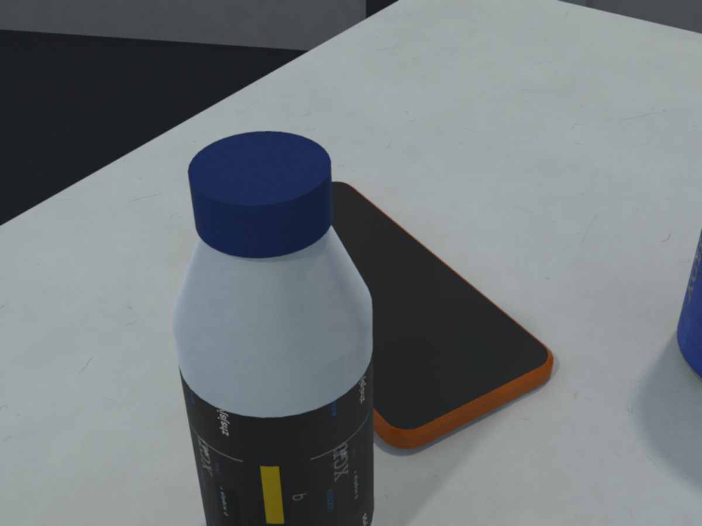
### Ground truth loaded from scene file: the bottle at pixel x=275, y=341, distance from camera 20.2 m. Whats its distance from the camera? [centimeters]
Roughly 20.2 centimeters. The 20.2 m figure must have the wrong number or unit.

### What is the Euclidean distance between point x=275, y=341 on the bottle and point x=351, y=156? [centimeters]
roughly 25.5 centimeters

